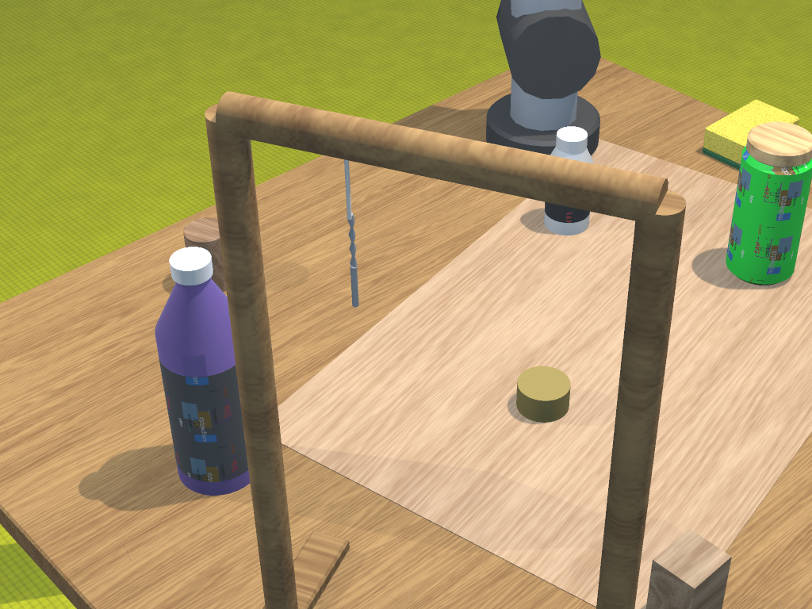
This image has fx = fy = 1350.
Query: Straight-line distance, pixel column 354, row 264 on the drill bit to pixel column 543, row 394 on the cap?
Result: 0.414 meters.
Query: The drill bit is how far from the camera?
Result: 0.747 meters.
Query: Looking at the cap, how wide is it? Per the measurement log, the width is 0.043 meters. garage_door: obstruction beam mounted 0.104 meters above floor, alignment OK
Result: 0.043 meters.
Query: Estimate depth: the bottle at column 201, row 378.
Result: 0.992 meters.
